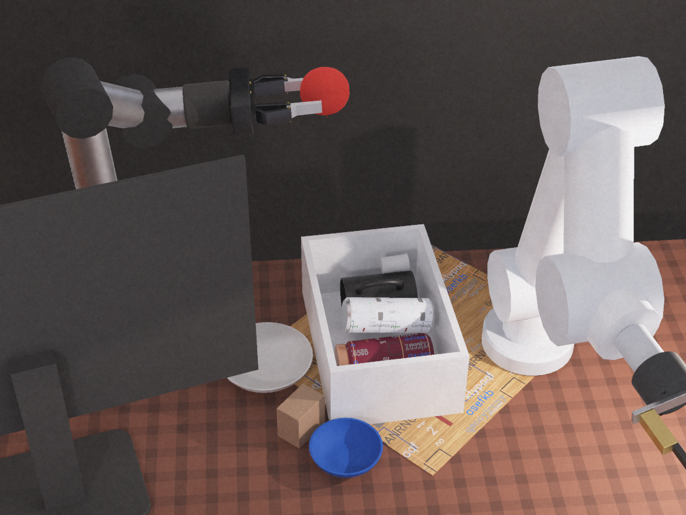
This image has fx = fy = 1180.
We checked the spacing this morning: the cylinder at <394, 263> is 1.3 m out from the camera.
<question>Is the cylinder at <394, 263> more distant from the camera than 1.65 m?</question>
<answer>no</answer>
